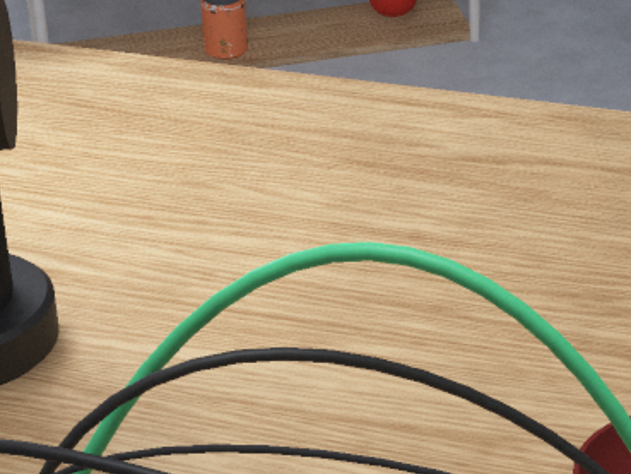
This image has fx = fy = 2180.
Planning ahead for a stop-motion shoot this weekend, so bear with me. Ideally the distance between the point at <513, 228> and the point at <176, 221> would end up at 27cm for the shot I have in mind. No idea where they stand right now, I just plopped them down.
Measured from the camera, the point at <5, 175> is 154.3cm away.
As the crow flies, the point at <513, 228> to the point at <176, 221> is 22.7cm.
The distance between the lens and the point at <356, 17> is 335.1cm.
